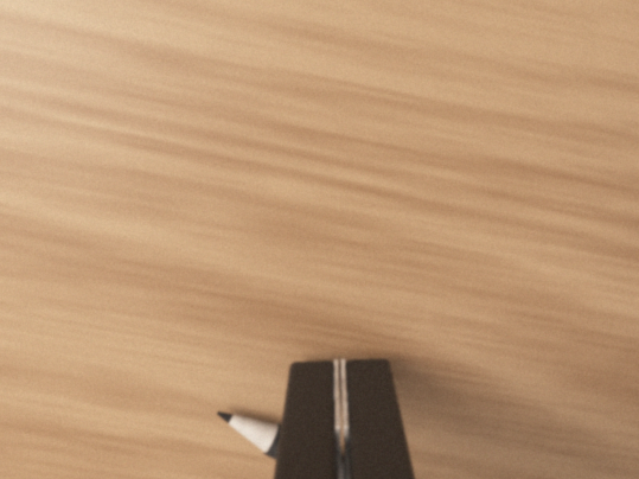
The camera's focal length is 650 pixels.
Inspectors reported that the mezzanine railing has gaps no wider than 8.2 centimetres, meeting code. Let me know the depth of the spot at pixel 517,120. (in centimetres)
15.2 cm.

